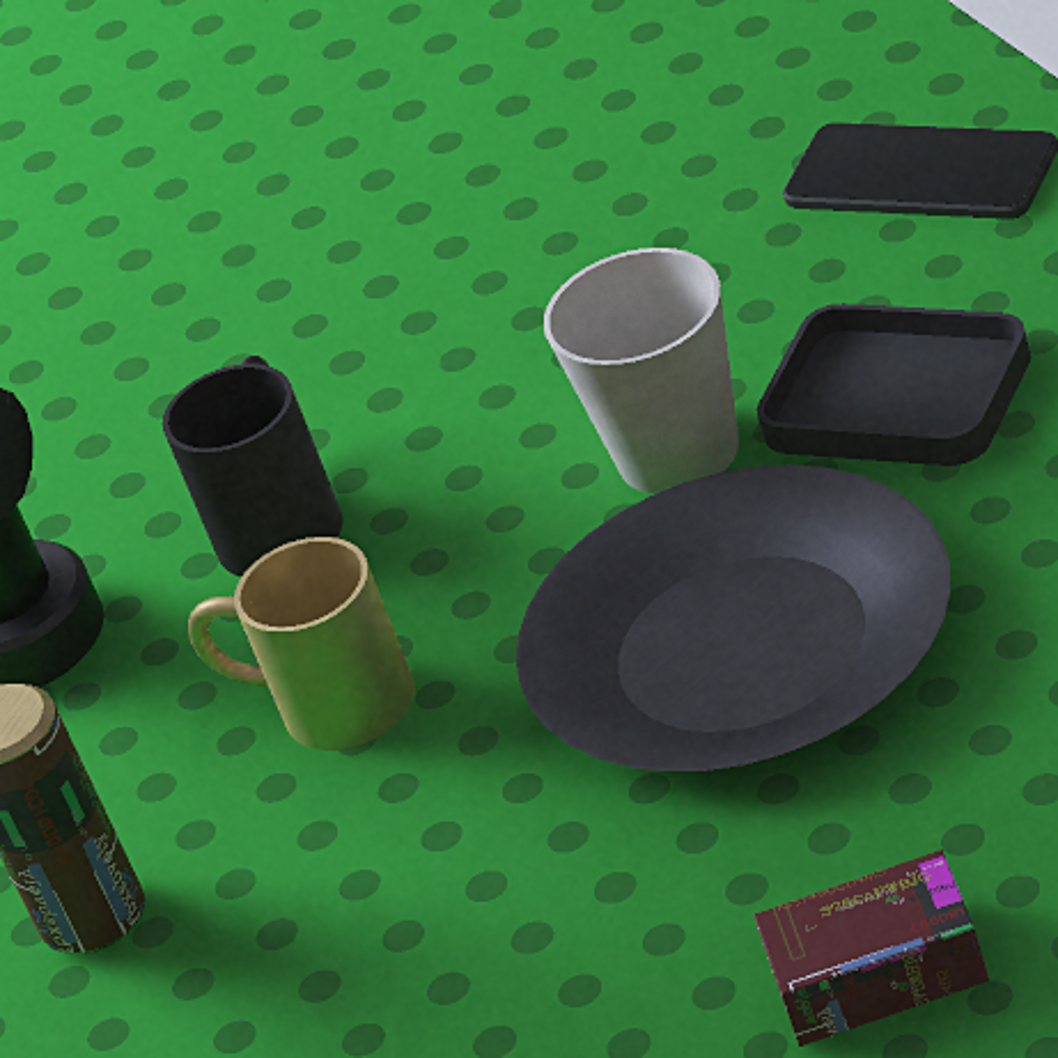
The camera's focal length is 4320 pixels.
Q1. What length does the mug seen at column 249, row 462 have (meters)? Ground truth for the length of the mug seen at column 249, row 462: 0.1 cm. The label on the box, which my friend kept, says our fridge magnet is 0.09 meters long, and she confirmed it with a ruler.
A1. Roughly 0.1 meters. The 0.1 cm figure must have the wrong number or unit.

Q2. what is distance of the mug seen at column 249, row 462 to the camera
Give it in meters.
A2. 2.16 meters

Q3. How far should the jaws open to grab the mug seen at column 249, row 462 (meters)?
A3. 0.07 meters

